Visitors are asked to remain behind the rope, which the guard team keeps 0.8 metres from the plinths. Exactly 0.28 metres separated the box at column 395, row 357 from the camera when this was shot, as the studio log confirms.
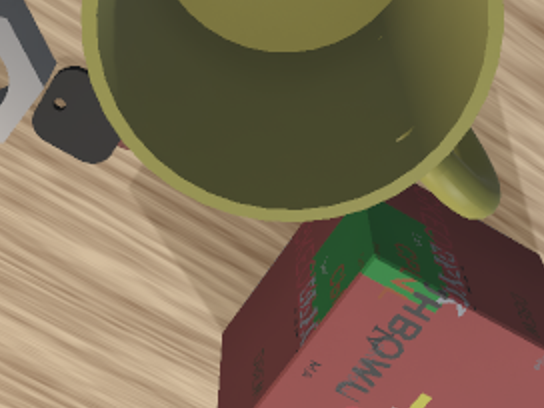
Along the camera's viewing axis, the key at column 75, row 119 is 0.313 metres out.
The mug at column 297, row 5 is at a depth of 0.295 metres.
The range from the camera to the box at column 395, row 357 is 0.28 metres.
